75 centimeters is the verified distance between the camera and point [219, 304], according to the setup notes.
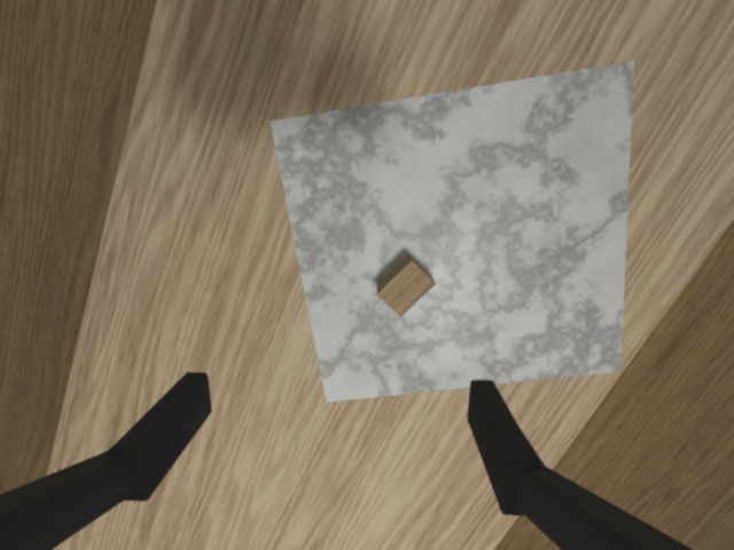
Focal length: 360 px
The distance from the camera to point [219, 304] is 75 centimeters.
